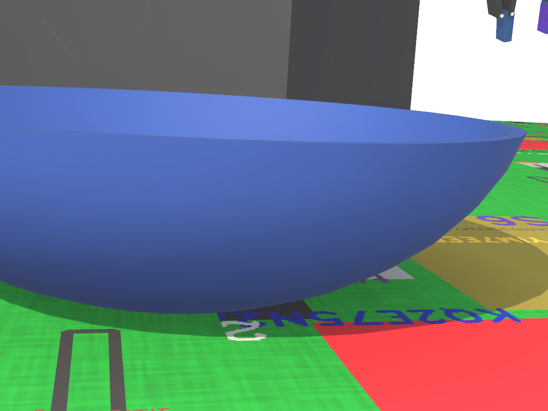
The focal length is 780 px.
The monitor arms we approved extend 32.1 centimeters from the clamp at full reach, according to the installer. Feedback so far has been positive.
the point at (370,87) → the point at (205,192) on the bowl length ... 41.1 centimeters
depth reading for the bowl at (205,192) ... 13.1 centimeters
